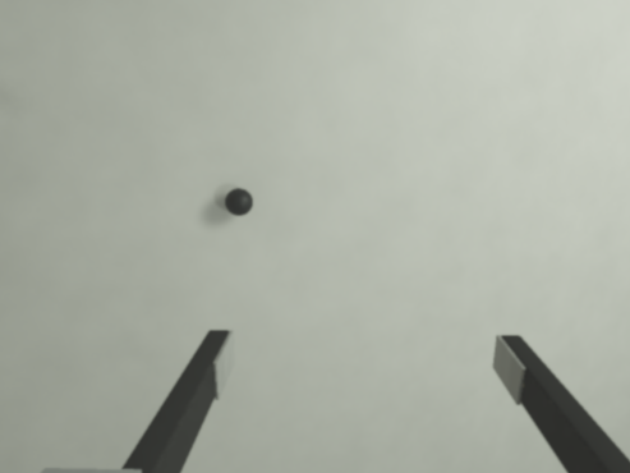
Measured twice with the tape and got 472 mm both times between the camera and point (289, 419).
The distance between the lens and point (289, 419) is 472 mm.
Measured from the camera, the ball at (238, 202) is 374 mm away.
